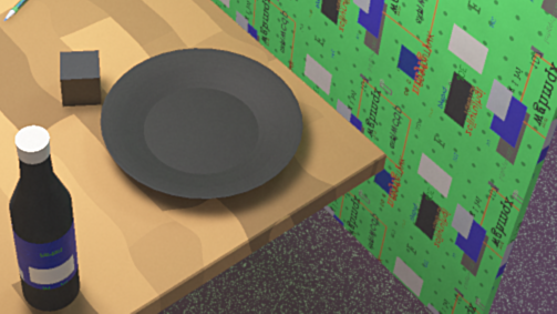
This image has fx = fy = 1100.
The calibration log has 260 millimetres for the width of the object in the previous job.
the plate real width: 235 millimetres
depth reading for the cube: 1292 millimetres
